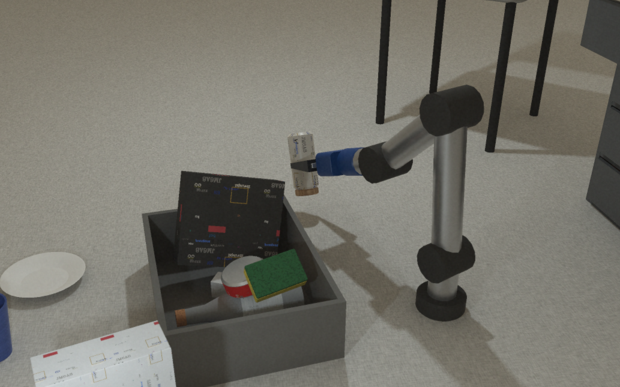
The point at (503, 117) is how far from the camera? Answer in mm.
2155
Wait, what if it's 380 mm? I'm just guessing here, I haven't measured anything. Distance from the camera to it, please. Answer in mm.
2155
